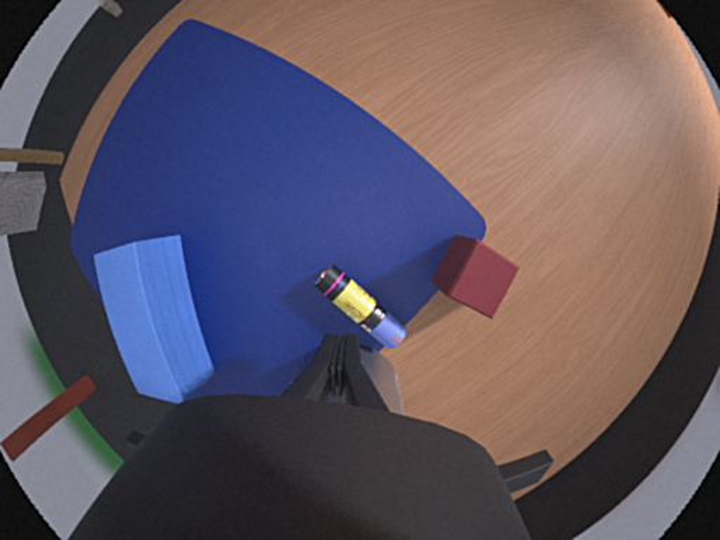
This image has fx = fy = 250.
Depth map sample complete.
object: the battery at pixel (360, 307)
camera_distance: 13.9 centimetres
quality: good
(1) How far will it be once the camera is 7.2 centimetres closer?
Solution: Going by the figure you gave, it's 6.7 centimetres.
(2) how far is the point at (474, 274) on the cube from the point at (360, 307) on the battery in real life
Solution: It comes to 6.4 centimetres.
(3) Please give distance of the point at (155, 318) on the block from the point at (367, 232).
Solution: Straight line: 14.4 centimetres.
